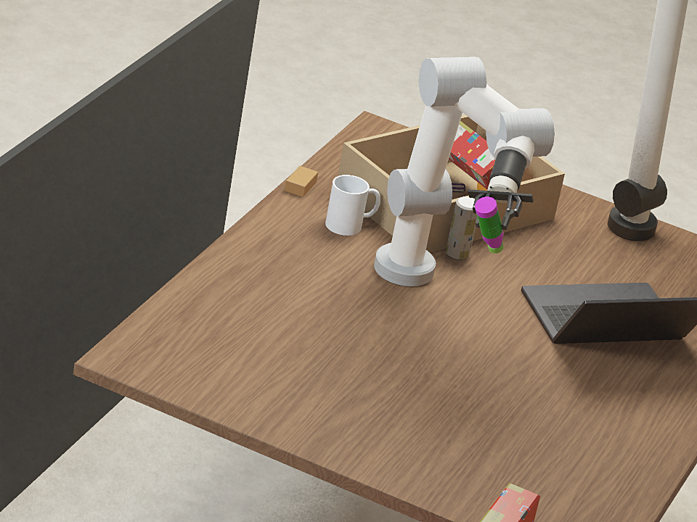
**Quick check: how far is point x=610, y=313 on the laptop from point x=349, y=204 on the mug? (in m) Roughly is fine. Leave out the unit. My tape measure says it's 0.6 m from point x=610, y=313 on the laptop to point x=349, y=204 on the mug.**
0.6

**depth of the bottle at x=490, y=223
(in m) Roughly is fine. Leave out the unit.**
4.4

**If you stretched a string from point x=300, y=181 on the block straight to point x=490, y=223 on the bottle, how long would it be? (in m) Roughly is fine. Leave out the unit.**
0.7

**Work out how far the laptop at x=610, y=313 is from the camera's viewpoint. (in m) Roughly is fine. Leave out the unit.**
4.6

